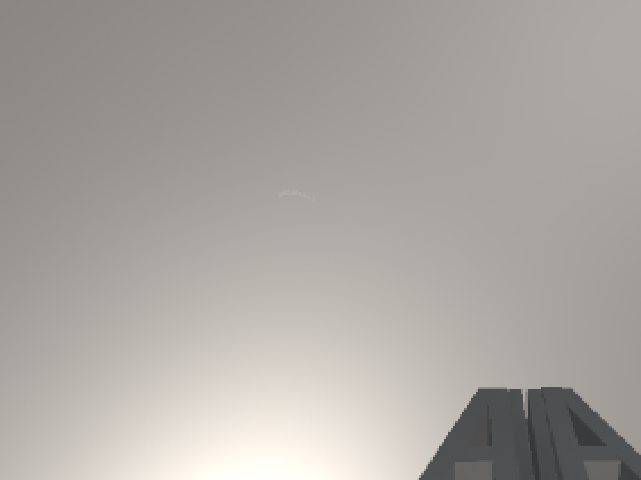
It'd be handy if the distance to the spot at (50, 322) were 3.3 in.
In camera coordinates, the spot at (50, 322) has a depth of 7.4 in.
